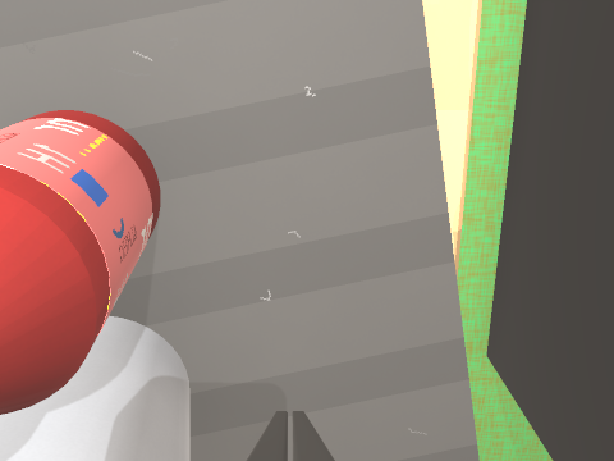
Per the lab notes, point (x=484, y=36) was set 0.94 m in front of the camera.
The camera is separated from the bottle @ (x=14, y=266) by 0.11 m.
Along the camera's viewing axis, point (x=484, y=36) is 0.94 m out.
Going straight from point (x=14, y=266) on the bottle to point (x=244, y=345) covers 0.12 m.
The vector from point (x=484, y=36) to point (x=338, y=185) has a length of 0.84 m.
